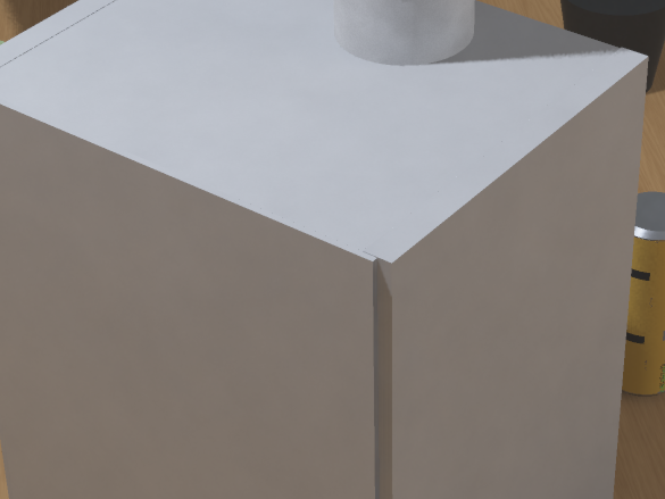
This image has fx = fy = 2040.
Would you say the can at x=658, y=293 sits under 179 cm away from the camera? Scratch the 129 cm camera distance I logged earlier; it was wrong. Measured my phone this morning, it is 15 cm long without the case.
yes

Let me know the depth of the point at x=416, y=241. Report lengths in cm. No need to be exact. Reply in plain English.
I'd estimate 94 cm.

